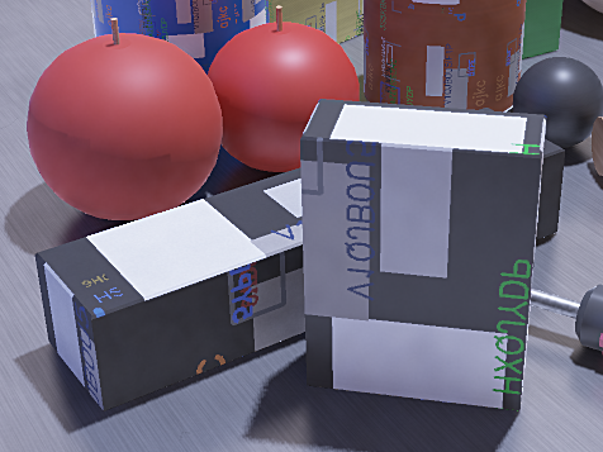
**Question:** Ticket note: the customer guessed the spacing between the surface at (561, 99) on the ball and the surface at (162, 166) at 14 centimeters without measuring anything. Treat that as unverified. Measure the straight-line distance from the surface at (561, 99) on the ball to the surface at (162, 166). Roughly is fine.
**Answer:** They're about 17 centimeters apart.

